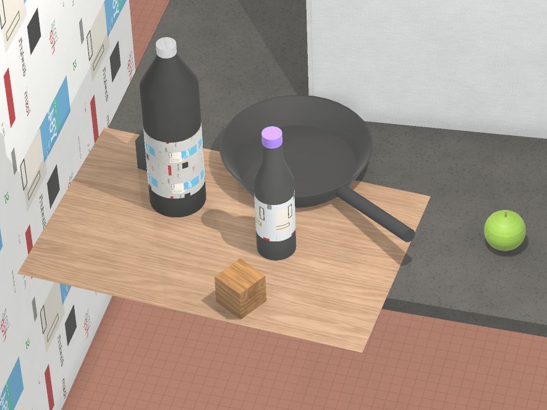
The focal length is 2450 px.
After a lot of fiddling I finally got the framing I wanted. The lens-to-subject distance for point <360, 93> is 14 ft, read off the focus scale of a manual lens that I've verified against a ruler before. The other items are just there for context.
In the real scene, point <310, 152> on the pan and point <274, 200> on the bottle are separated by 1 ft, point to point.
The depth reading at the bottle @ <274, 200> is 13 ft.
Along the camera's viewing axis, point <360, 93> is 14 ft out.
